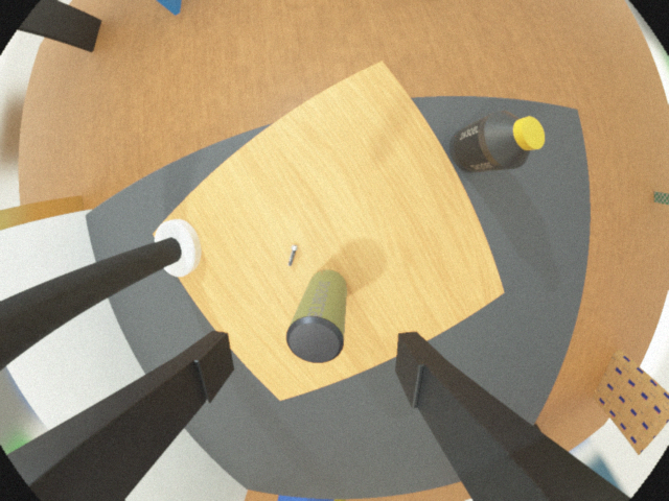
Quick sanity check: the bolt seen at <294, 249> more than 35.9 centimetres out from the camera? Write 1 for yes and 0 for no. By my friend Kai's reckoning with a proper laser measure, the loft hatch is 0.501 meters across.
0

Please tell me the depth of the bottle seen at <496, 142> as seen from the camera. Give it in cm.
about 17.5 centimetres

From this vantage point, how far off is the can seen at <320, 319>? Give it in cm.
about 19.7 centimetres

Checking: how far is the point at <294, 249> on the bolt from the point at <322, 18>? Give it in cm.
about 117.9 centimetres

